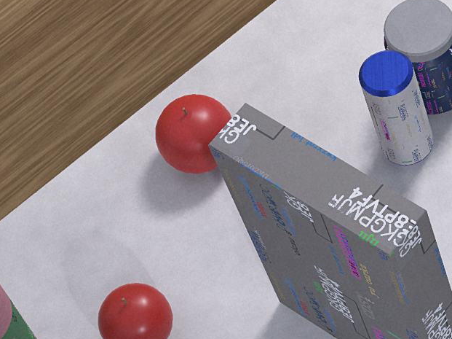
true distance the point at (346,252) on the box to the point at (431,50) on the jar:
0.32 m
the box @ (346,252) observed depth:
1.85 m
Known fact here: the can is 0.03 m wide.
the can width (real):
0.03 m
